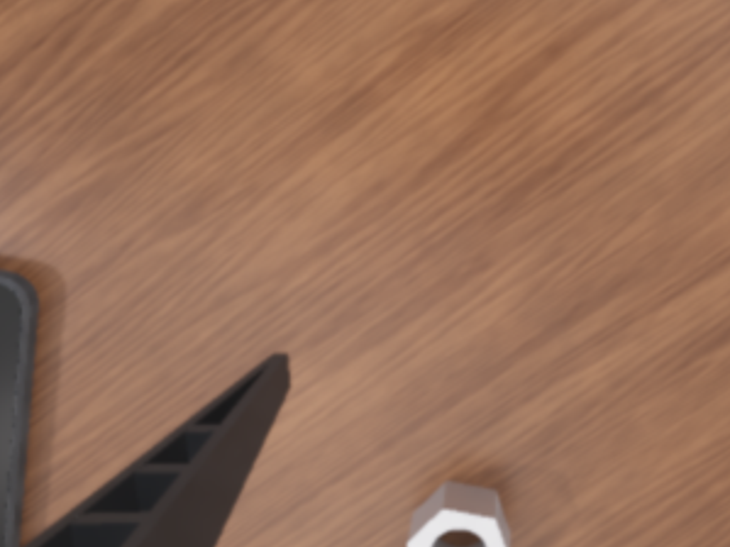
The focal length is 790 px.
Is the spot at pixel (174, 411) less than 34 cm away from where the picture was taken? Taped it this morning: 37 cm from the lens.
Nope

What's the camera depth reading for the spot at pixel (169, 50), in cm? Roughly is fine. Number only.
32

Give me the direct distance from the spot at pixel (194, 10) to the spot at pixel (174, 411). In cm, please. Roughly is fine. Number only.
17

